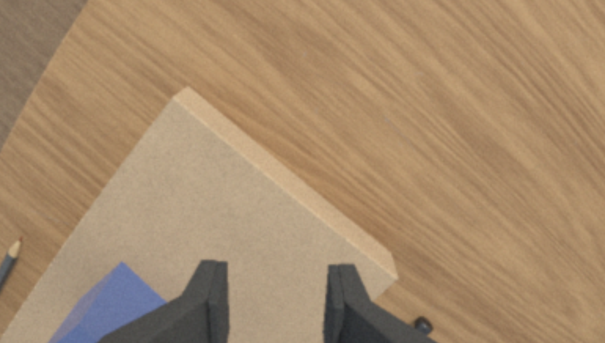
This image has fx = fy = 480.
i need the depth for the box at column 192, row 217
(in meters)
roughly 0.205 meters

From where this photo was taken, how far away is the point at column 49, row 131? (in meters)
roughly 0.221 meters

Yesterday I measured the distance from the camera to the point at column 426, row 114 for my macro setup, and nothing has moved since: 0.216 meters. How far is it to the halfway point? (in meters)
0.108 meters

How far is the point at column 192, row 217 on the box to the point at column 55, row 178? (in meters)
roughly 0.087 meters

